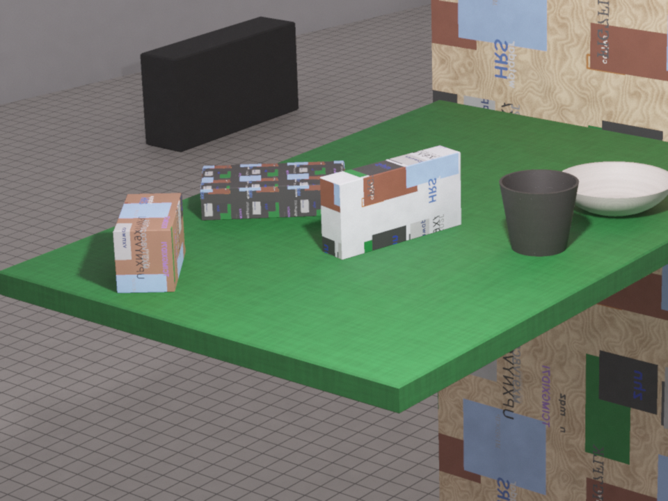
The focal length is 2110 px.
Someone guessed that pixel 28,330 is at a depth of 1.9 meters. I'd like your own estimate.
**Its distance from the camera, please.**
About 4.29 meters

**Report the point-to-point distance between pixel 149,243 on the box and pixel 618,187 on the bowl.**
About 0.62 meters

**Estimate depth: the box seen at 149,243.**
About 2.31 meters

